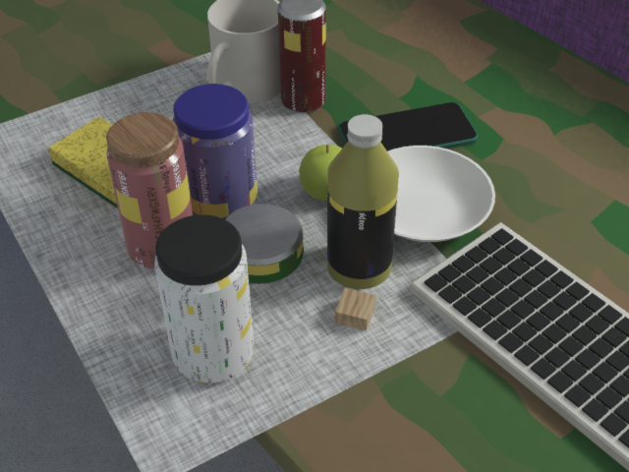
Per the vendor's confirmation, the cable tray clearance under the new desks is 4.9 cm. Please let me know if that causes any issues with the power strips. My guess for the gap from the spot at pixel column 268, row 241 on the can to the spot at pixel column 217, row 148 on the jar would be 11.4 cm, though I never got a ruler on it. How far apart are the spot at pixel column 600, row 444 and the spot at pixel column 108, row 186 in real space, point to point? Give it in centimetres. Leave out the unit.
54.7
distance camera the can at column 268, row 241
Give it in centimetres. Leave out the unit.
91.3
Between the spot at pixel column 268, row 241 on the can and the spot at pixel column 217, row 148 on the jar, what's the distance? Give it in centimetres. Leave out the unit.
10.3
